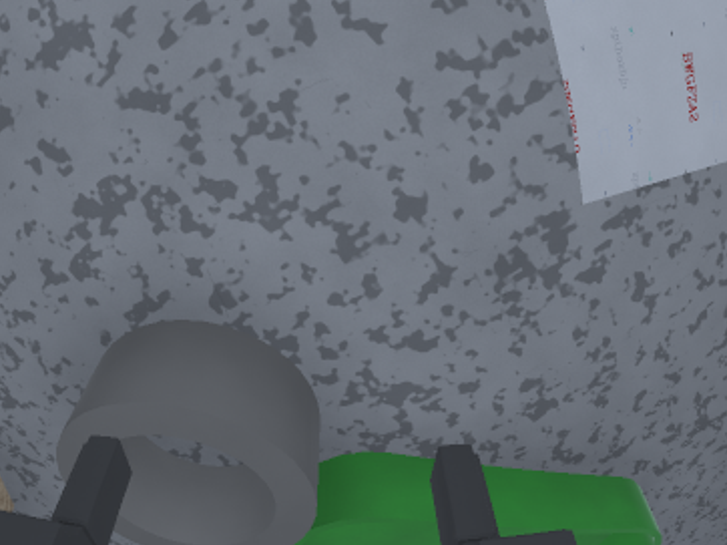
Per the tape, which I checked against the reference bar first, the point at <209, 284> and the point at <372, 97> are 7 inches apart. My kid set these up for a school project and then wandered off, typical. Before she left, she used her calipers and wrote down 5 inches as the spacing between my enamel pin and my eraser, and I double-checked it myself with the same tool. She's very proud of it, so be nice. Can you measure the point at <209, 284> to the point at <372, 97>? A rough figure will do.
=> 7 inches
